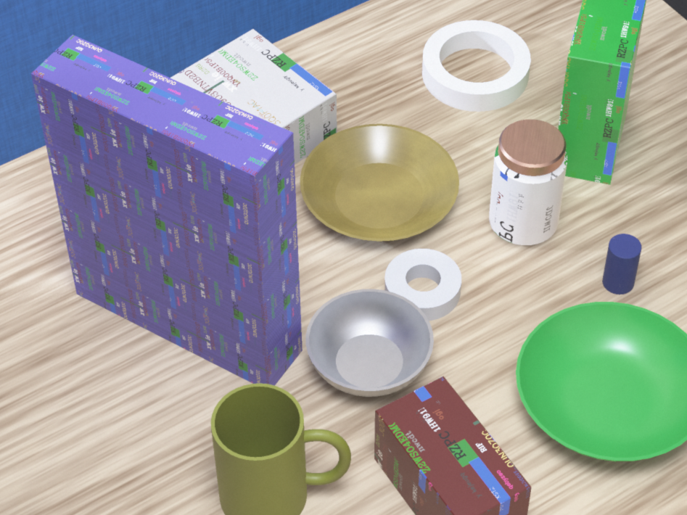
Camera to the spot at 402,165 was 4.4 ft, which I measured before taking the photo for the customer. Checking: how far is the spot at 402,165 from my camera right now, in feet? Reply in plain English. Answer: The z-distance from the camera to the spot at 402,165 is 4.4 ft.
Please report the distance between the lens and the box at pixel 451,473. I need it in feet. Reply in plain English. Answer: Along the camera's viewing axis, the box at pixel 451,473 is 3.6 ft out.
